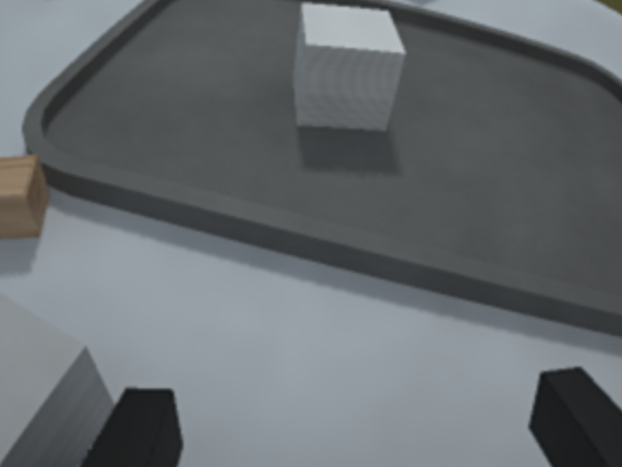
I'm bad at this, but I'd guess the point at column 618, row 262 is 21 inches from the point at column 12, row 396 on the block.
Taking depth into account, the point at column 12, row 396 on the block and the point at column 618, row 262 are 7 inches apart.
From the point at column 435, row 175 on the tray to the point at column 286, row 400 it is 4 inches.
